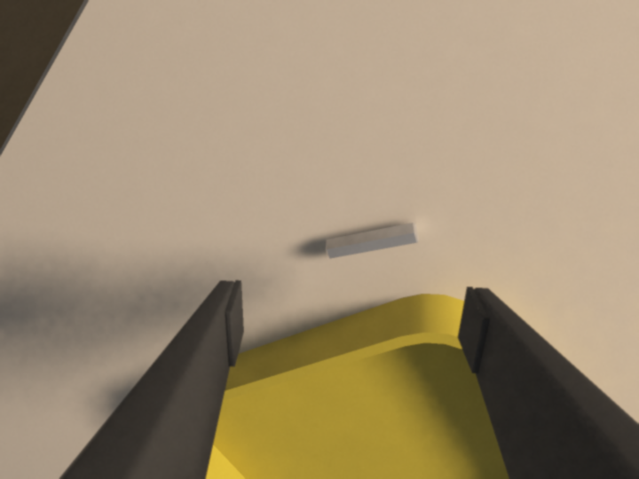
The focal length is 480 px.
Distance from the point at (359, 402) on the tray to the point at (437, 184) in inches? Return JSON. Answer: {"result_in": 4.3}
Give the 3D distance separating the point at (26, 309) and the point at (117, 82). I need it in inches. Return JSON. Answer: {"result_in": 5}
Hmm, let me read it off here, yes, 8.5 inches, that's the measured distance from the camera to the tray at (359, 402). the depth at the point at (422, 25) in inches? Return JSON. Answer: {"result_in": 5.4}
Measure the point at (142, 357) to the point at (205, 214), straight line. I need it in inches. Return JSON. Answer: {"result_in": 3.6}
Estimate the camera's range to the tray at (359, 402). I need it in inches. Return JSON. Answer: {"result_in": 8.5}
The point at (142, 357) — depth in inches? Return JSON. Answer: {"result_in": 9}
